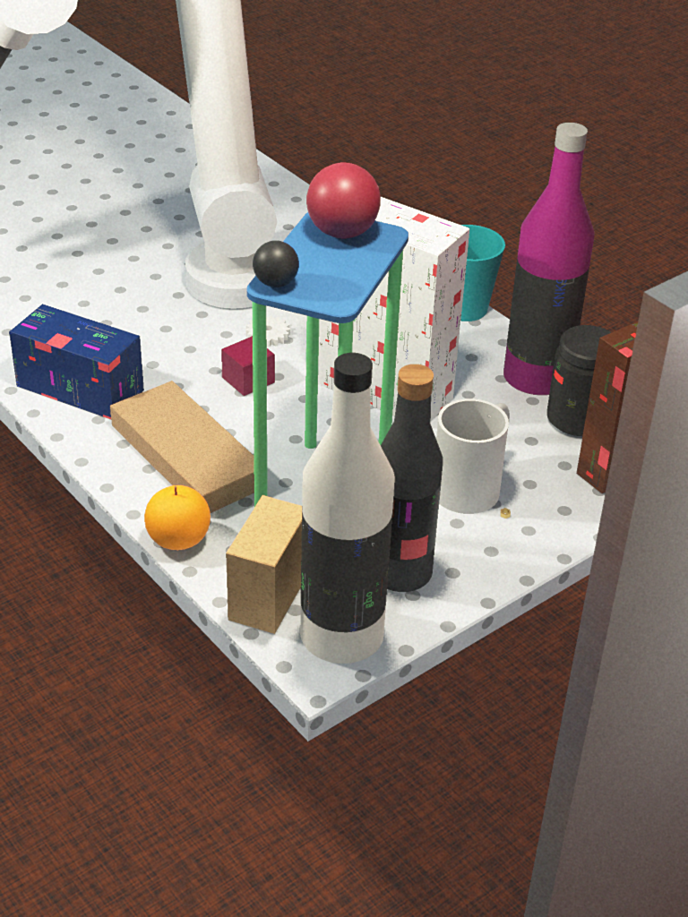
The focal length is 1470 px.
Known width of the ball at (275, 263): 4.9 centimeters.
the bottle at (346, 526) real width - 9.4 centimeters.
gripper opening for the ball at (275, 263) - 4.9 centimeters.
